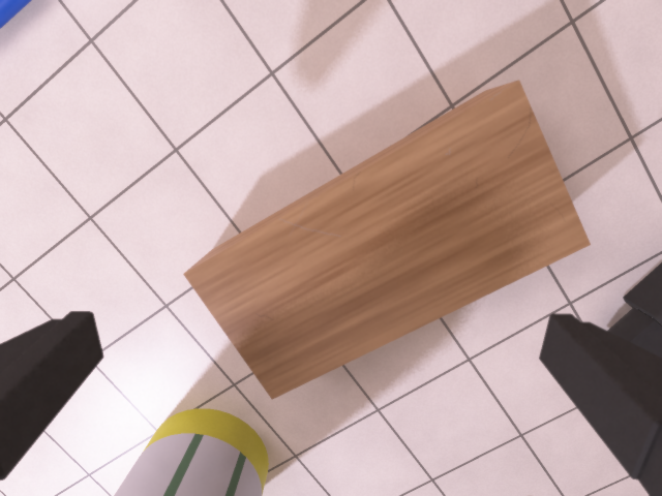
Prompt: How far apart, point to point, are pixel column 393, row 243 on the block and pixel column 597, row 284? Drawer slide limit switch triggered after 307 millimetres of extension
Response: The Euclidean distance from pixel column 393, row 243 on the block to pixel column 597, row 284 measures 87 millimetres.

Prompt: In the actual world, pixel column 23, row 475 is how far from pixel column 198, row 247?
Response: The 3D distance between pixel column 23, row 475 and pixel column 198, row 247 comes to 144 millimetres.

